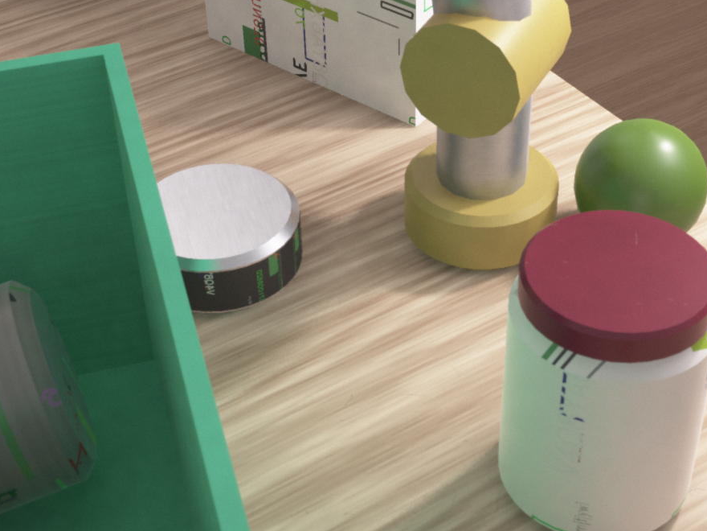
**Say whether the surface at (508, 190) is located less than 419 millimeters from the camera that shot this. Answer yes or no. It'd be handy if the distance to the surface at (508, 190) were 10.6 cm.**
No.

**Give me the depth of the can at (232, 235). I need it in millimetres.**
657

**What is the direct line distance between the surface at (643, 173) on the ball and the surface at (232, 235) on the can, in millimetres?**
200

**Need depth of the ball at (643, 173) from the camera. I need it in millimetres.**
649

